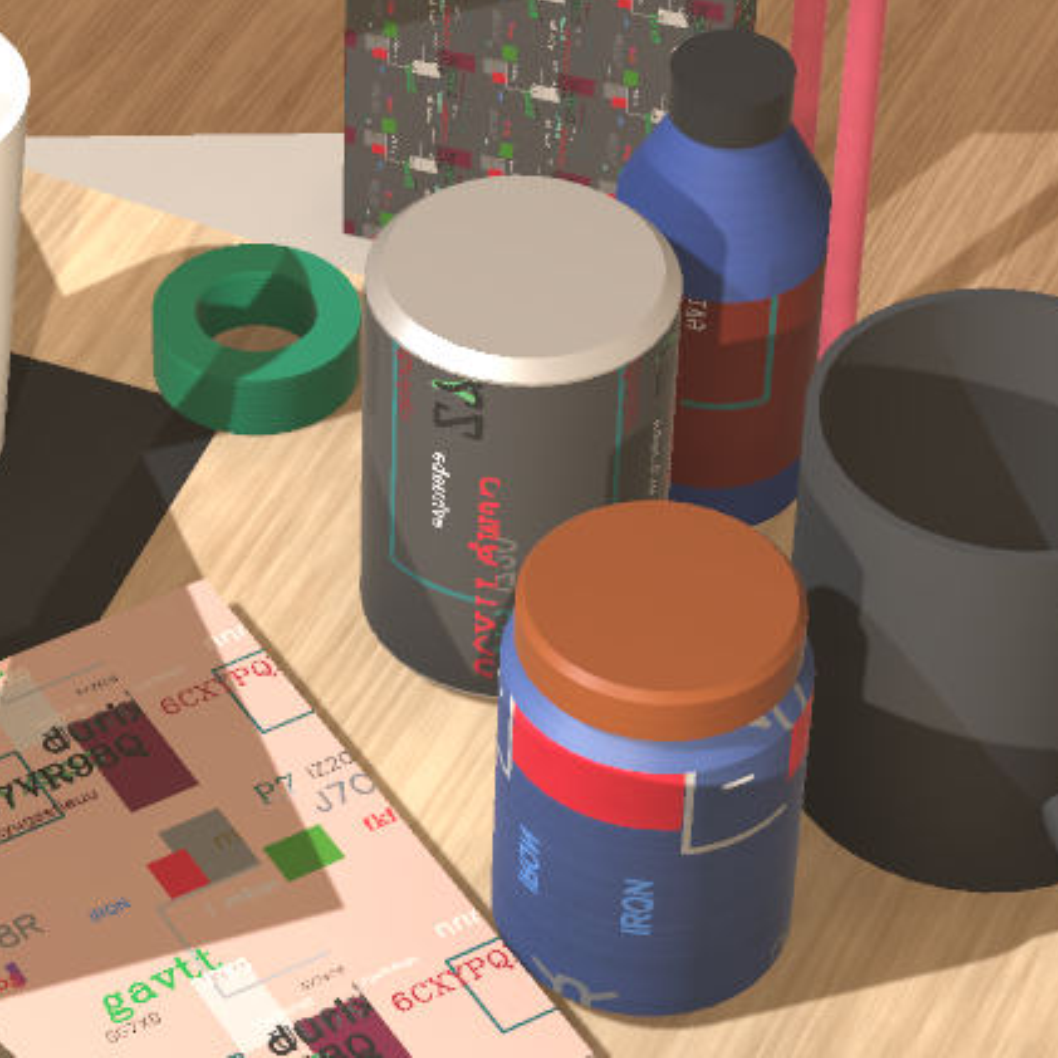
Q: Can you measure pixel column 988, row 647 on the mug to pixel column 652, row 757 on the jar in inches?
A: About 3.4 in.
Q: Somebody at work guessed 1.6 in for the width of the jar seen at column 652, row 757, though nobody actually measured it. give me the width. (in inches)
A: About 2.6 in.
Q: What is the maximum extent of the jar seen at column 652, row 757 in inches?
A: About 4.6 in.
